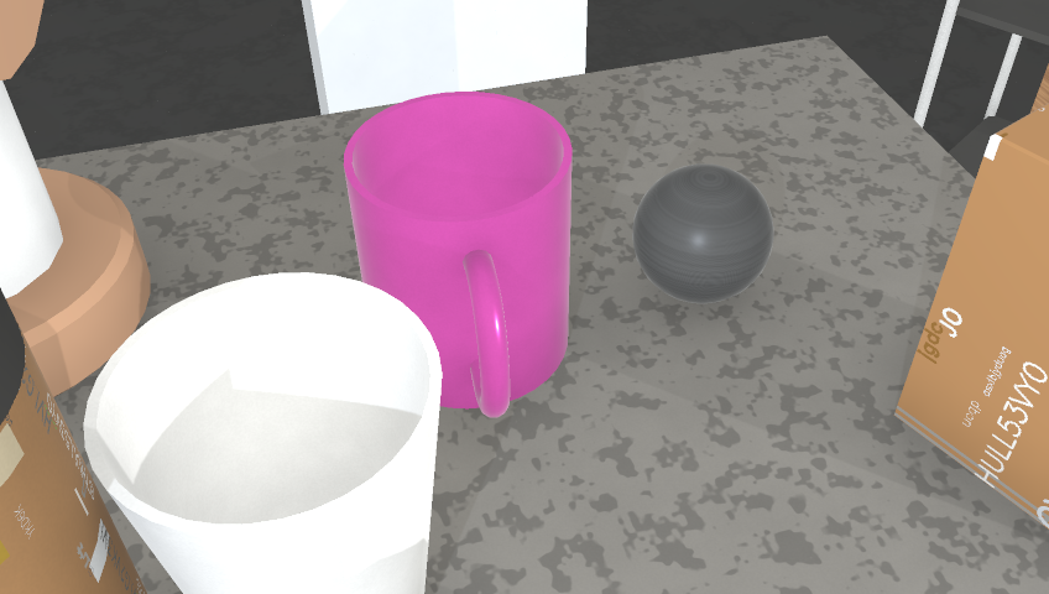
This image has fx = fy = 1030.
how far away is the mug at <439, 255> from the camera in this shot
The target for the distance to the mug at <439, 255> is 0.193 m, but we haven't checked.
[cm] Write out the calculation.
Physical size ≈ 7.6 cm
Edge pixels: (358, 252), (569, 256)
Size in the image = √((569 − 358)² + (256 − 252)²) = 211 px
Distance = focal length × physical size / size in the image = 1030 × 7.6 / 211 = 37.1 cm
